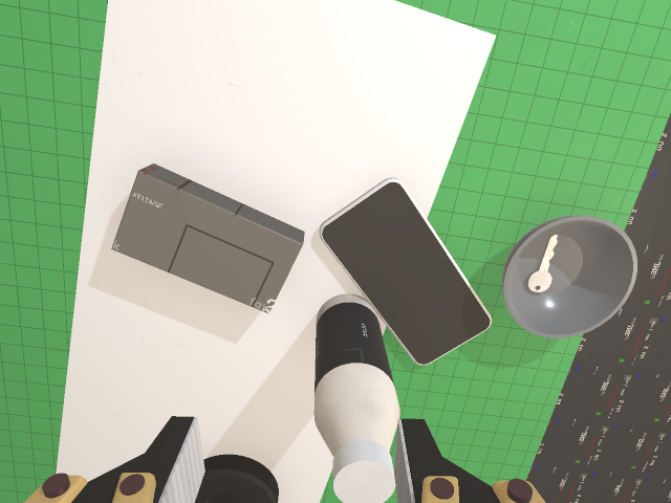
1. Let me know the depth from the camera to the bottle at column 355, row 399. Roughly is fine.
0.24 m
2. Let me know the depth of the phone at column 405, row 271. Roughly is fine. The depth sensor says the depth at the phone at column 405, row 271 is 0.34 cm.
About 0.34 m, going by the photo. Is 0.34 cm a typo?
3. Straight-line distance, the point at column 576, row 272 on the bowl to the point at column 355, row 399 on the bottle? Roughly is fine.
0.22 m
